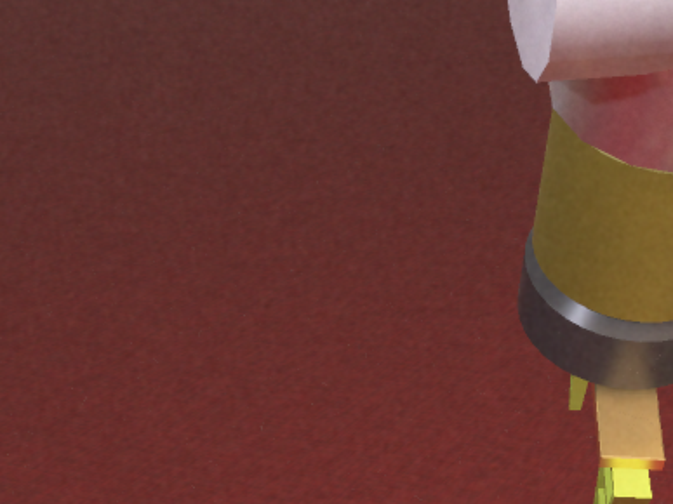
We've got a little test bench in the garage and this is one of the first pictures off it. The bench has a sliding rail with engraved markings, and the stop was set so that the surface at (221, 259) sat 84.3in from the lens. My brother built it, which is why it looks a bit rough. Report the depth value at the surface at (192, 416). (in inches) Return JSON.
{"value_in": 65}
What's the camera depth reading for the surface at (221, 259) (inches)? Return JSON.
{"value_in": 84.3}
